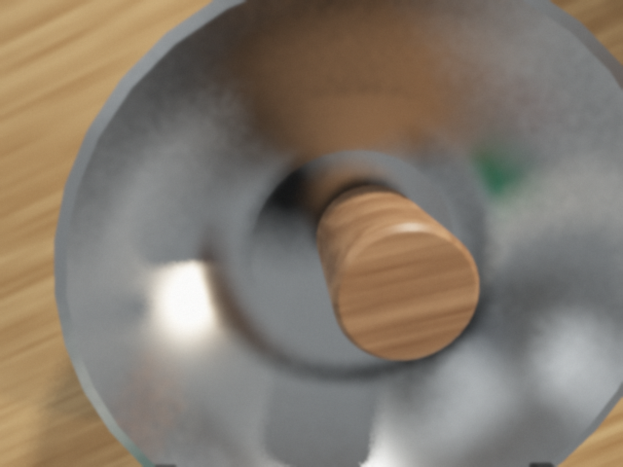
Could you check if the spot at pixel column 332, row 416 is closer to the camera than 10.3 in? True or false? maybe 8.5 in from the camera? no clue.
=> true
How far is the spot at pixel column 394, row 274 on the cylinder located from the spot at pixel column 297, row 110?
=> approx. 2.5 in
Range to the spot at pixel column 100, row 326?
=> approx. 5.4 in
